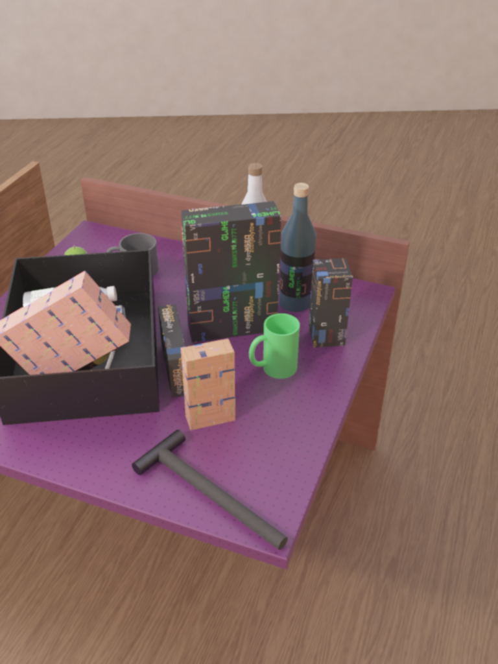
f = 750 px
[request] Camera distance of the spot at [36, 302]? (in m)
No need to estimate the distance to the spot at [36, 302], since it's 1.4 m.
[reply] 1.4
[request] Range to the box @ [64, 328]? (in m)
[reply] 1.38
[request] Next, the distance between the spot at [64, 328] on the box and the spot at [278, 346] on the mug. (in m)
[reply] 0.42
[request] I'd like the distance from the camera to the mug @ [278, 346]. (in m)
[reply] 1.49
